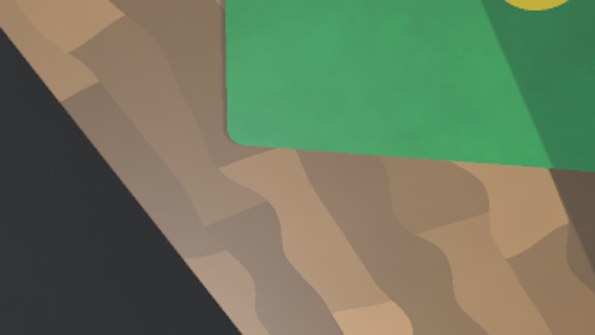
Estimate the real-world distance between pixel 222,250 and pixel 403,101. 14.3 cm.
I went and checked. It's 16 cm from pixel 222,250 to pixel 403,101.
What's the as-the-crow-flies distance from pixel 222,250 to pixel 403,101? 16 cm.
